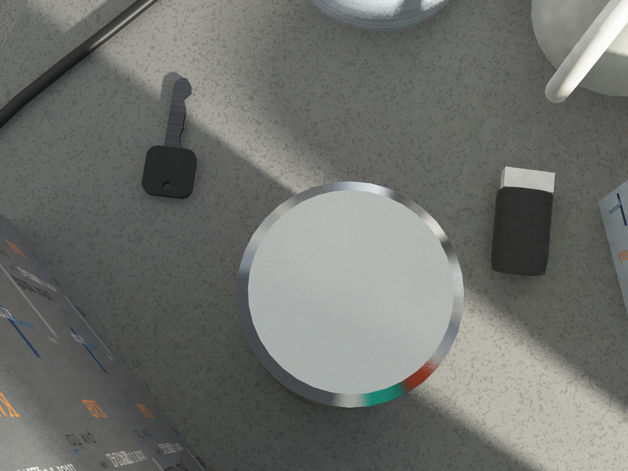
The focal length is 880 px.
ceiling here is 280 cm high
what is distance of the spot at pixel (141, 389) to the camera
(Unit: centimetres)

37.3

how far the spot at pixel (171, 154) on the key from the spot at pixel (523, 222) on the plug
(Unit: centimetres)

15.9

